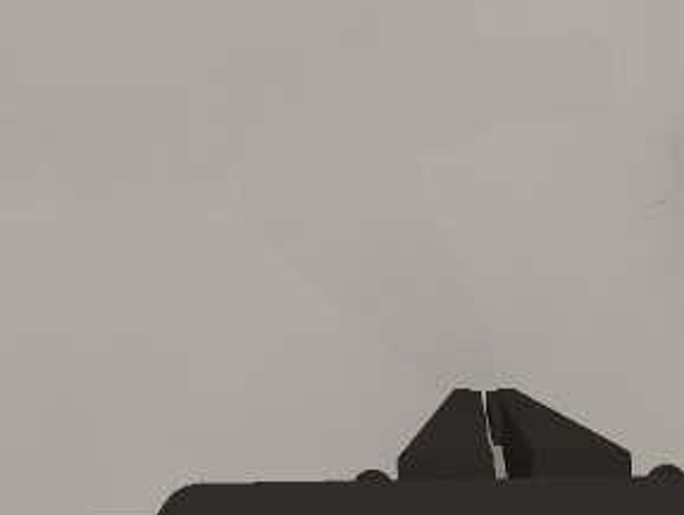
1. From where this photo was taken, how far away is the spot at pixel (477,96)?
157 millimeters
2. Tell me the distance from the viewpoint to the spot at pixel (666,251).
157 millimeters
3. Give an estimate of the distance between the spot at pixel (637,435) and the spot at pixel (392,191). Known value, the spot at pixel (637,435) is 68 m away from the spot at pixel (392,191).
I think there's been a mix-up: it looks like 68 millimeters, not 68 m.
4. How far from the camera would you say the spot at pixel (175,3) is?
156 millimeters
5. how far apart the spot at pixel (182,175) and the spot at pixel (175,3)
33 millimeters
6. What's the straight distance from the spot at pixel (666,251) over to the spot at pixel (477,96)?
49 millimeters
